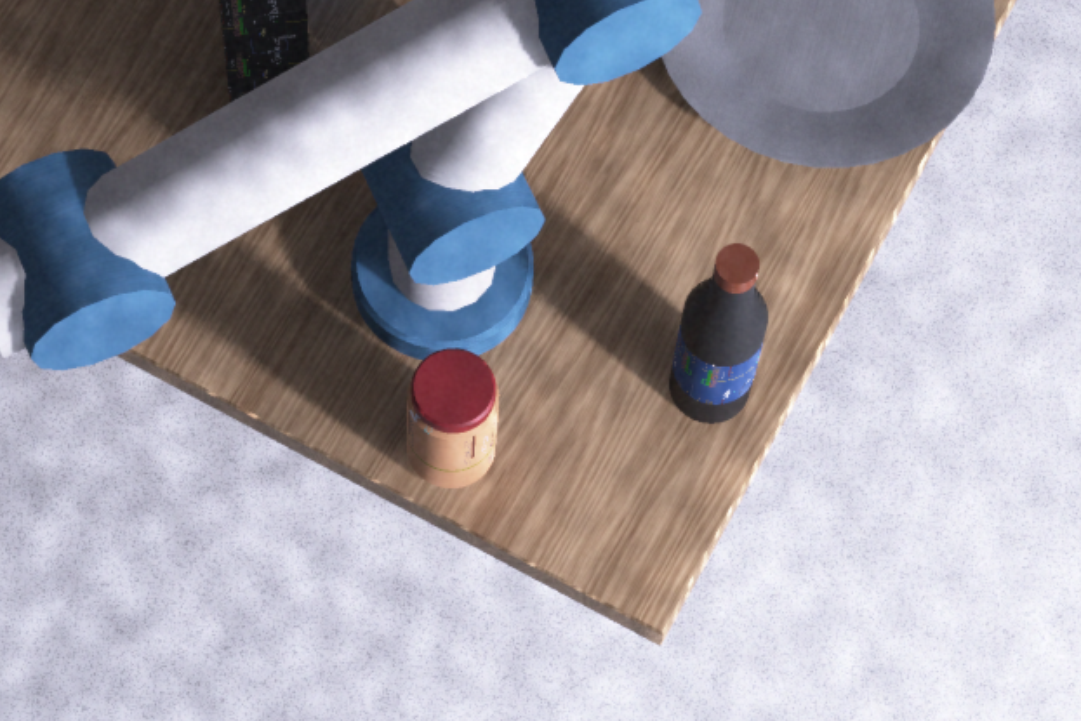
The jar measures 6 cm across.
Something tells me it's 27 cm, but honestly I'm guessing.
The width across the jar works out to 6 cm.
